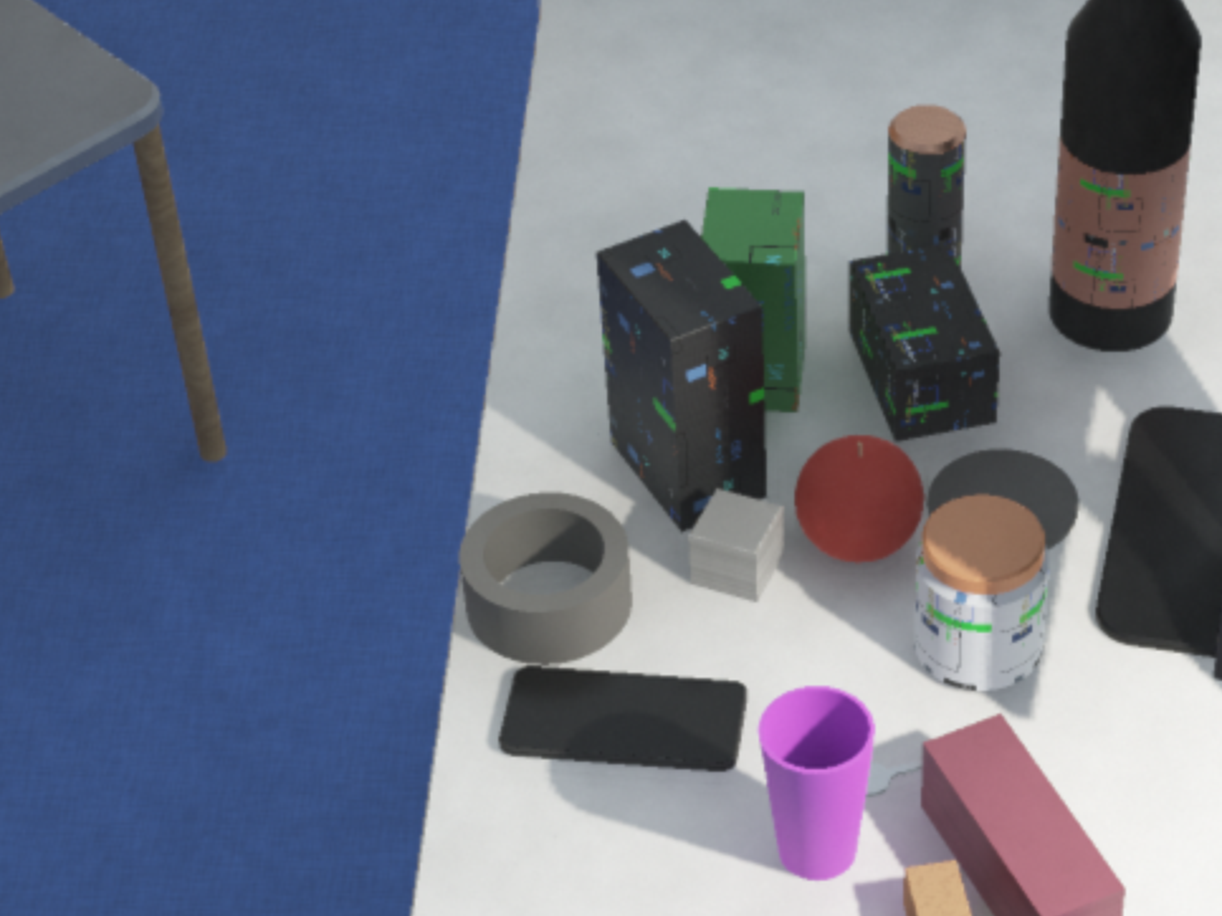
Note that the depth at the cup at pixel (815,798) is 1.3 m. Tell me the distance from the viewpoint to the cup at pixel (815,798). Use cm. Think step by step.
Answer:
Depth = 130.0 cm (from the question)
No estimate is needed, so the answer is 130.0 cm.
